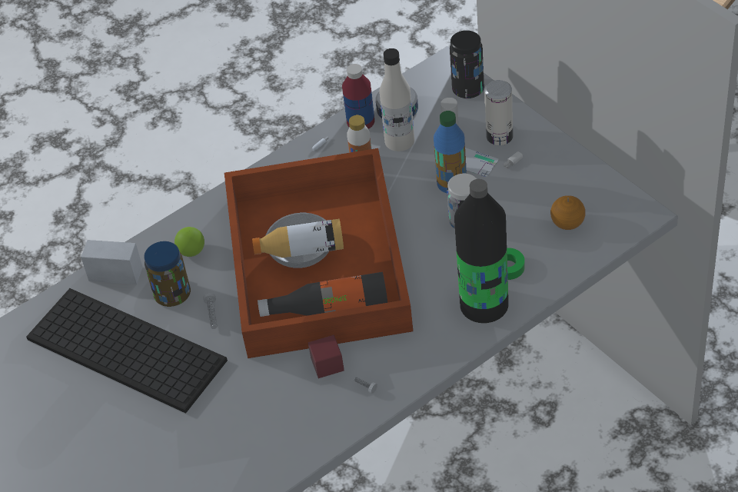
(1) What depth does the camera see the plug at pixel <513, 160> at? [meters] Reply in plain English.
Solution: The depth is 3.12 metres.
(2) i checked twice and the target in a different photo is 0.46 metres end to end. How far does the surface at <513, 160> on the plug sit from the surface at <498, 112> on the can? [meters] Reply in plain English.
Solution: My estimate is 0.1 metres.
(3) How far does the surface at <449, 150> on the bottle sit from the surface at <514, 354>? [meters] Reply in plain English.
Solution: Straight line: 0.9 metres.
